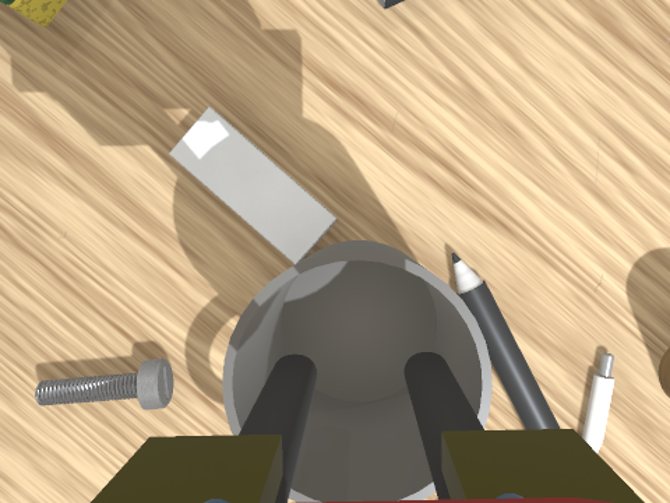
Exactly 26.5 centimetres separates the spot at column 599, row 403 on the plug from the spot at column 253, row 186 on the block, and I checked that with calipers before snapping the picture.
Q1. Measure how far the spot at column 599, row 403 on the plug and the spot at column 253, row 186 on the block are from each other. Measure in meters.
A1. 0.265 metres

